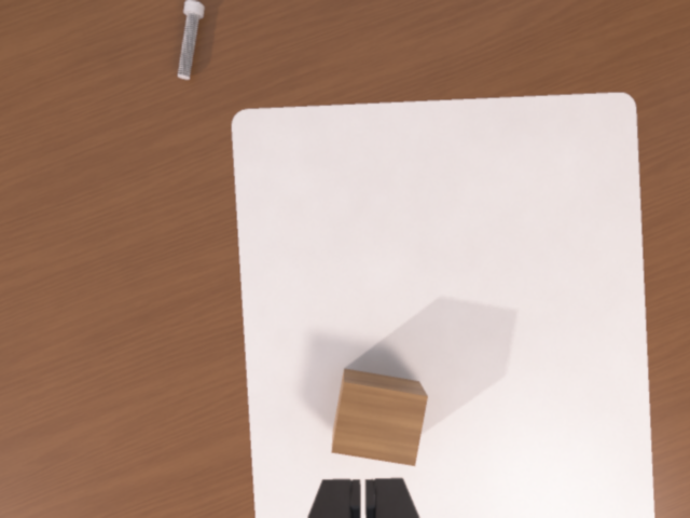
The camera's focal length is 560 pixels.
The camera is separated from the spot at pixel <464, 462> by 38.9 cm.
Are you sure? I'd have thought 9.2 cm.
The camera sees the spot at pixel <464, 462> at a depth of 38.9 cm.
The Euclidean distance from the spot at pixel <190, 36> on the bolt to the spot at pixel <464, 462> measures 34.5 cm.
